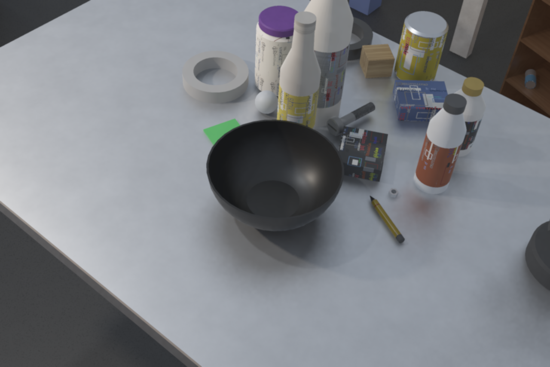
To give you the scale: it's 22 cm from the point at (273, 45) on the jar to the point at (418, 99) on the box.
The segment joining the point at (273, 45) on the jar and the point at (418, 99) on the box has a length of 22 cm.
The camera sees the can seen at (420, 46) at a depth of 99.2 cm.
